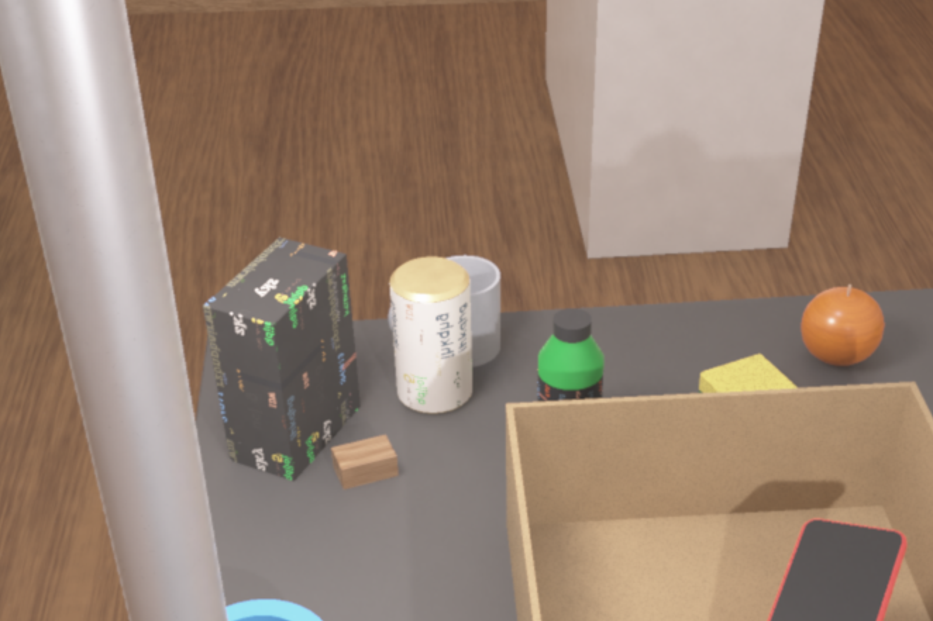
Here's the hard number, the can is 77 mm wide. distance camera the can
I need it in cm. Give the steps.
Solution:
Actual size ≈ 7.7 cm, as given
Endpoints: (393, 336), (469, 334)
Apparent size = √((469 - 393)² + (336 - 334)²) = 76 px
Focal length ≈ 1400 px
Distance = focal length × actual size / apparent size = 1400 × 7.7 / 76 = 141.8 cm
